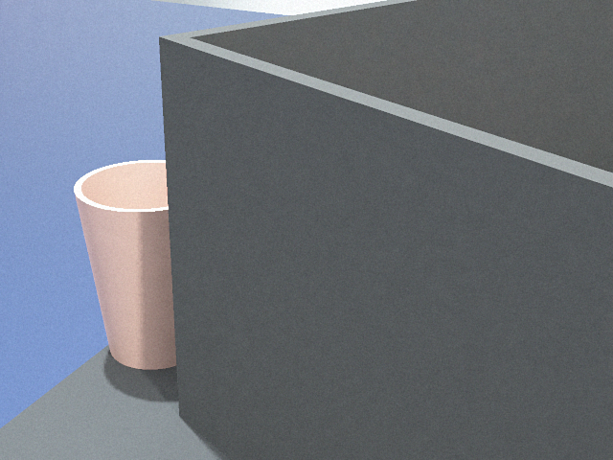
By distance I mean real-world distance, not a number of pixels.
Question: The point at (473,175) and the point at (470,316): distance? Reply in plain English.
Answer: Taking depth into account, the point at (473,175) and the point at (470,316) are 4.1 centimeters apart.

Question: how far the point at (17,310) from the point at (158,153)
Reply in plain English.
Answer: Straight-line distance, the point at (17,310) to the point at (158,153): 115.7 centimeters.

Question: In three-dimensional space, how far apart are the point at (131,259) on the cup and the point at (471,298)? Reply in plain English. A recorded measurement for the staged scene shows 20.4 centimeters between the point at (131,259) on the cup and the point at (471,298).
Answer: The segment joining the point at (131,259) on the cup and the point at (471,298) has a length of 20.4 centimeters.

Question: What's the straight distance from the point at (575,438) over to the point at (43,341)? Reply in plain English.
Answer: Going straight from the point at (575,438) to the point at (43,341) covers 204.4 centimeters.

